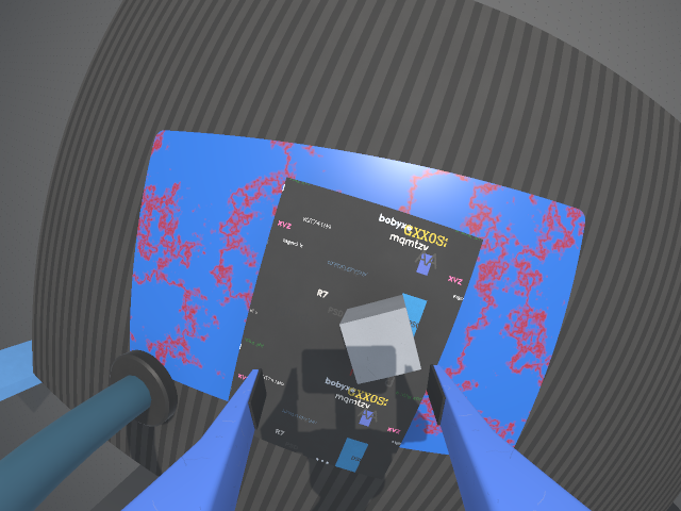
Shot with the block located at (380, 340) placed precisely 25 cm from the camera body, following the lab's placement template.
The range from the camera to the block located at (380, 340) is 25 cm.
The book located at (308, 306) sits 31 cm from the camera.
